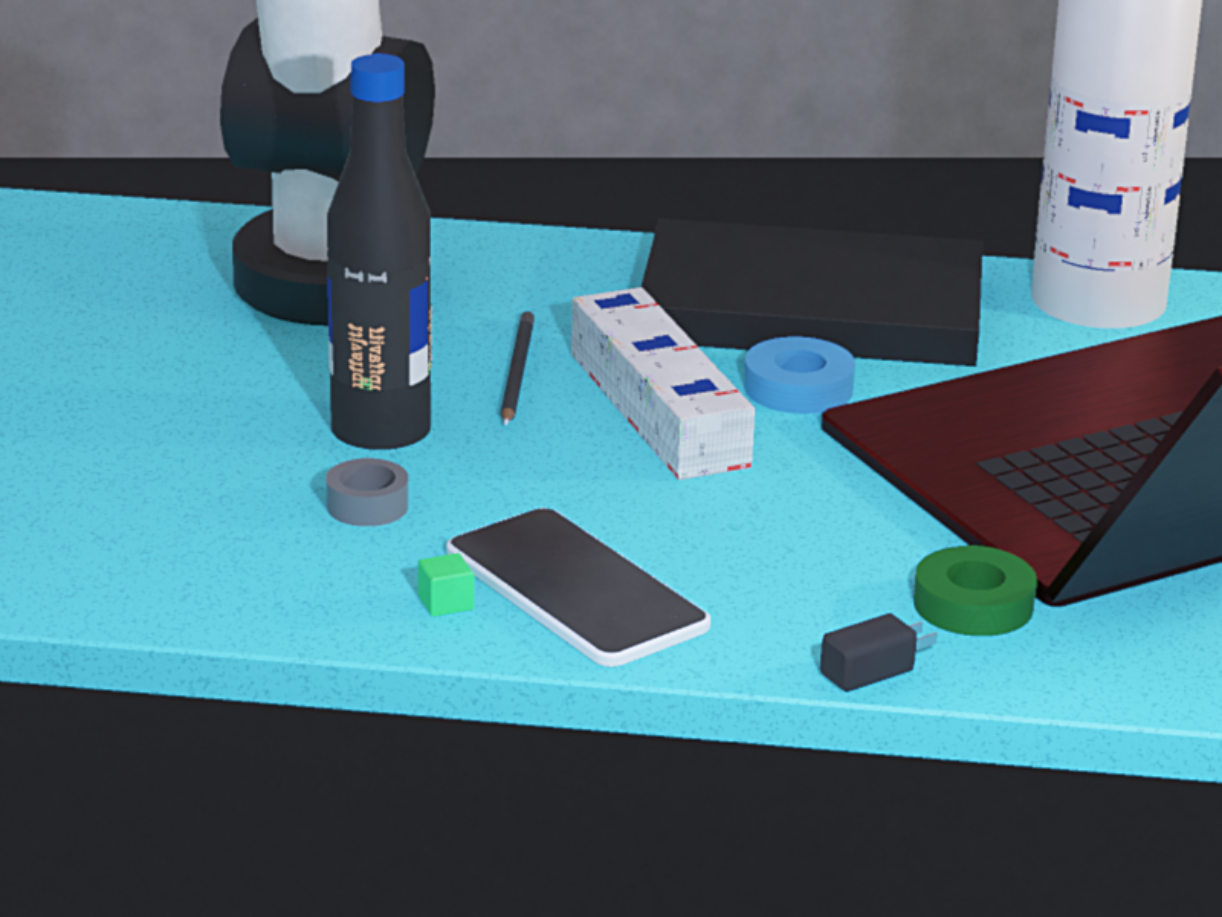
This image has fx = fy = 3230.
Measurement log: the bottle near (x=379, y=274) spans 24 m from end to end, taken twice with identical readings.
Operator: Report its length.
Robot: I think there's been a mix-up: it looks like 24 centimetres, not 24 m.
